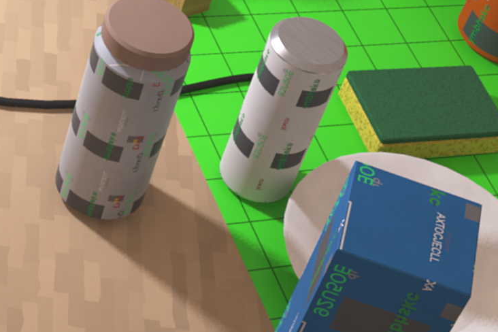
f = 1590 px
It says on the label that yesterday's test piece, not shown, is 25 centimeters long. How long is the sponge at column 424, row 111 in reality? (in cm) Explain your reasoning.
Distance from the camera ~ 119.8 cm
Endpoints: (350, 115), (497, 109)
Apparent size = sqrt((497 - 350)**2 + (115 - 109)**2) = 147 px
True size = distance from the camera * apparent size / focal length = 119.8 * 147 / 1590 = 11.1 cm
